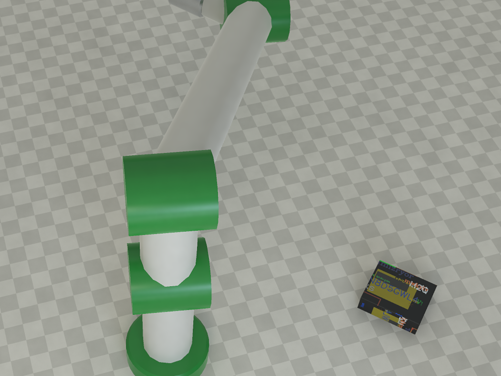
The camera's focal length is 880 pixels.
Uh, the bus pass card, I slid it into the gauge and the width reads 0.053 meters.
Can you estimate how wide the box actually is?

0.08 meters

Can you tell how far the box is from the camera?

1.2 meters

